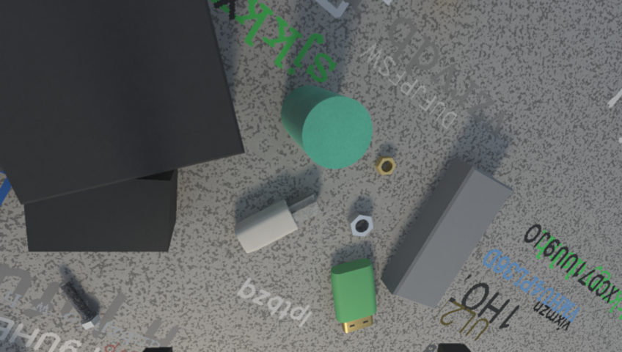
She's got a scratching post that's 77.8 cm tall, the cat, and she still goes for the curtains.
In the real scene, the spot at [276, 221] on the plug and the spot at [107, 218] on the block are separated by 7.6 cm, point to point.
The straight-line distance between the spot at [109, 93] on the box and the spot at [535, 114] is 22.7 cm.
